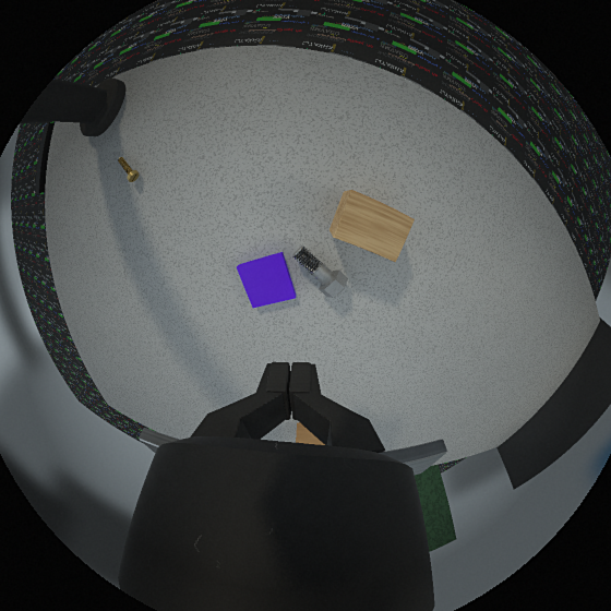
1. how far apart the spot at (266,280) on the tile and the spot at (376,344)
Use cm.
15.8 centimetres
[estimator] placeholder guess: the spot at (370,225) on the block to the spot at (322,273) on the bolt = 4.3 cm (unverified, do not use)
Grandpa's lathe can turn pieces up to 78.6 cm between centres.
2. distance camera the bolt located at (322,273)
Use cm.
19.4 centimetres
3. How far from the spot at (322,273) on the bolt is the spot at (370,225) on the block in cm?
6.5 centimetres
